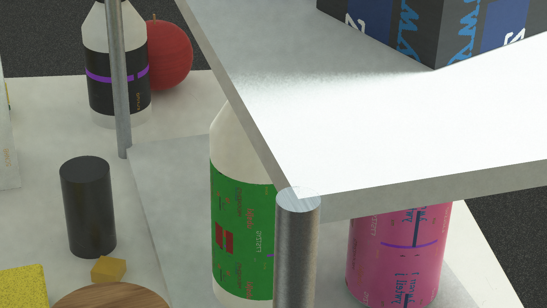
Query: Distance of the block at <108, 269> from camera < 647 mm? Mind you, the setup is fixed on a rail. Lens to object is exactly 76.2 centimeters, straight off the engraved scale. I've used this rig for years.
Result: No
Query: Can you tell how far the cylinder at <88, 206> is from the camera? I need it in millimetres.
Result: 761
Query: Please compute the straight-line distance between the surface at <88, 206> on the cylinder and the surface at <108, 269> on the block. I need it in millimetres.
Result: 60
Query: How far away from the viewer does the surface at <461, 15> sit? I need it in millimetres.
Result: 393
